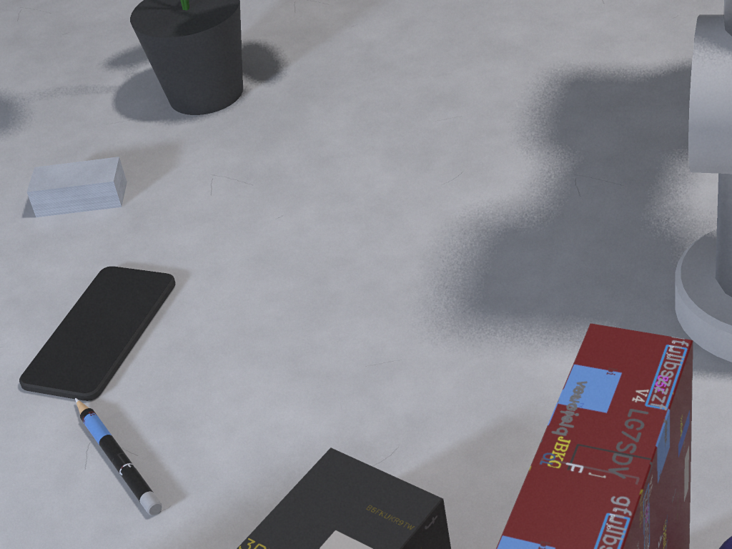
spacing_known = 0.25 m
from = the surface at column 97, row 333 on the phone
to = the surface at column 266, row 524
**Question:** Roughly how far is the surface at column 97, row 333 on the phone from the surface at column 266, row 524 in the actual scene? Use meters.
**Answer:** The stated value is 0.25 m.

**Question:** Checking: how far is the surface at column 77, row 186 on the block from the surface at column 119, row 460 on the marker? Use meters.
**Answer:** Straight line: 0.272 m.

